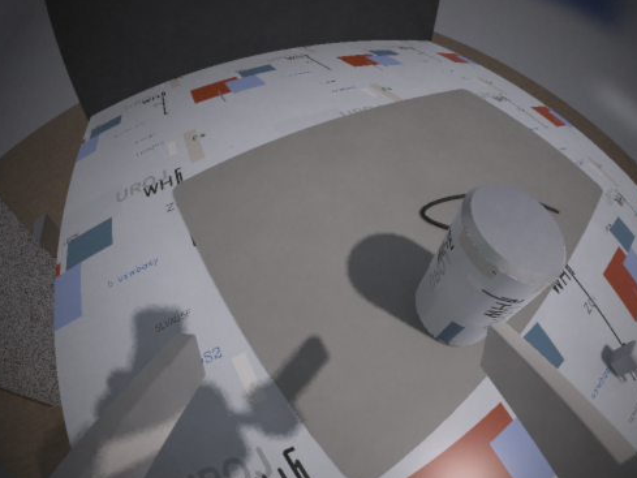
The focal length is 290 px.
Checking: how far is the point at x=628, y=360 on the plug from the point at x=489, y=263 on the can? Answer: 24.1 centimetres
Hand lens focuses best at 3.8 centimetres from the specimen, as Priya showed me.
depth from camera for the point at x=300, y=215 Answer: 28.7 centimetres
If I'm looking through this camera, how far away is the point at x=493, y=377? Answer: 7.7 centimetres
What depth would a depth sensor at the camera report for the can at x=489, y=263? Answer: 12.8 centimetres
